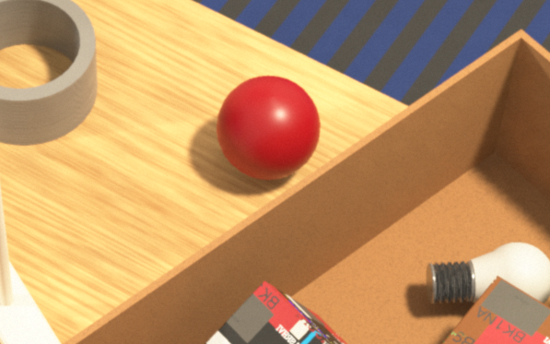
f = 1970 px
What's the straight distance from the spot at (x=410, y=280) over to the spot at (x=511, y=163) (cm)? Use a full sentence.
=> In the real scene, the spot at (x=410, y=280) and the spot at (x=511, y=163) are separated by 11.4 centimeters, point to point.
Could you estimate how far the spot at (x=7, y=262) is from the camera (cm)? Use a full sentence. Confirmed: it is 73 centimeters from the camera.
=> The z-distance from the camera to the spot at (x=7, y=262) is 73 centimeters.
